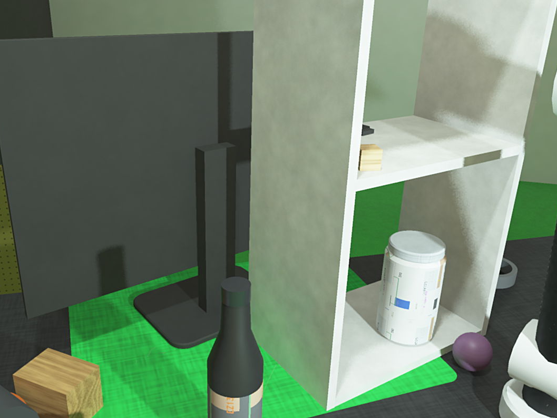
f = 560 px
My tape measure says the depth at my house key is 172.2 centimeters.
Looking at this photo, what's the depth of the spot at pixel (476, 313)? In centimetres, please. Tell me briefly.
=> I'd say 87.8 centimeters.
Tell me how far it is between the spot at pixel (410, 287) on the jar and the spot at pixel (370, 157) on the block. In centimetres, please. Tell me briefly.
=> The distance is about 24.7 centimeters.
